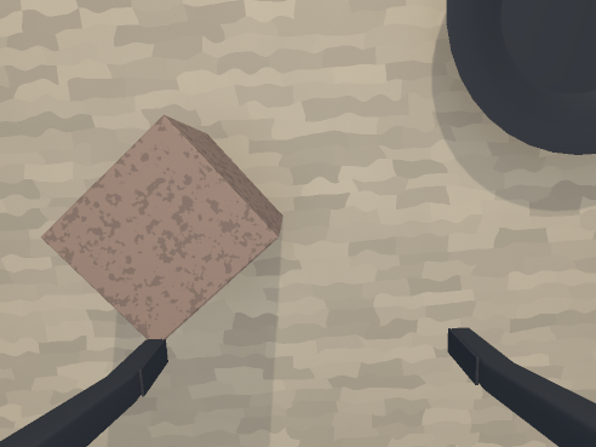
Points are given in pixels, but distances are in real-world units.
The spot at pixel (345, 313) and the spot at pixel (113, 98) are 18.9 cm apart.
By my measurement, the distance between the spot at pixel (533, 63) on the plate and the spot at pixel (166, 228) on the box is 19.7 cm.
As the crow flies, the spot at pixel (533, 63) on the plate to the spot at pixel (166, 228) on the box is 19.7 cm.
